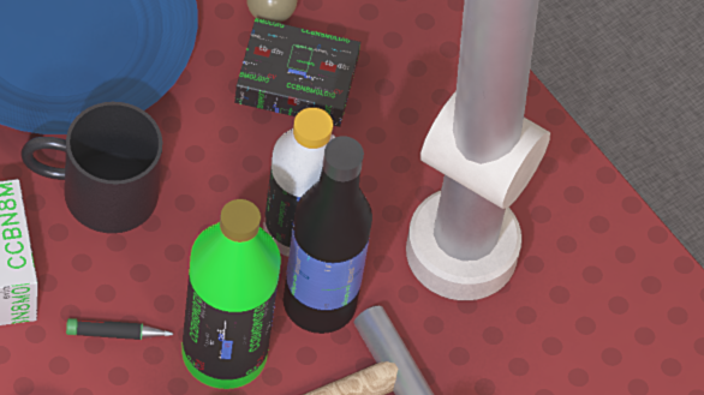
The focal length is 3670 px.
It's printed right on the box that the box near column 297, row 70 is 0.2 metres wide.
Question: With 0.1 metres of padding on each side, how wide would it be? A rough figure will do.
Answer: 0.4 metres

